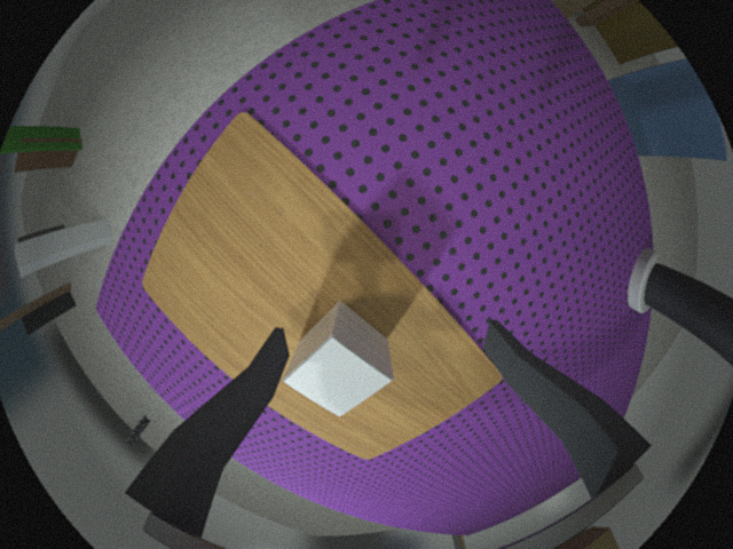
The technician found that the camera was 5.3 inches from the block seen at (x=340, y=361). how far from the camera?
5.3 inches.
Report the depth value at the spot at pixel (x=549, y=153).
The camera is 5.6 inches from the spot at pixel (x=549, y=153).
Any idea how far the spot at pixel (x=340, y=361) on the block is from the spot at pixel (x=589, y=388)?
Straight line: 15.9 inches.
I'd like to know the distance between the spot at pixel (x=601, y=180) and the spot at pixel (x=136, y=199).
It comes to 74.5 inches.
